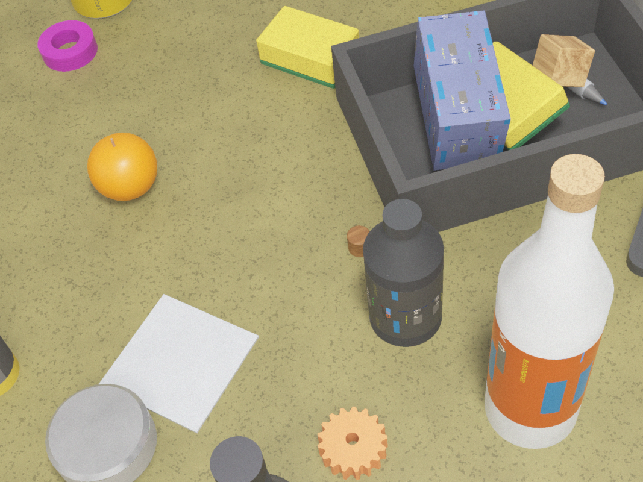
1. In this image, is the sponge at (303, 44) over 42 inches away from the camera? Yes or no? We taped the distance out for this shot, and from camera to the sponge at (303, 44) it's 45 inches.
yes
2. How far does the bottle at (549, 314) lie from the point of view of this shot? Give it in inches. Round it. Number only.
27
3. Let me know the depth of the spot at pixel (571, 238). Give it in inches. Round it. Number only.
25
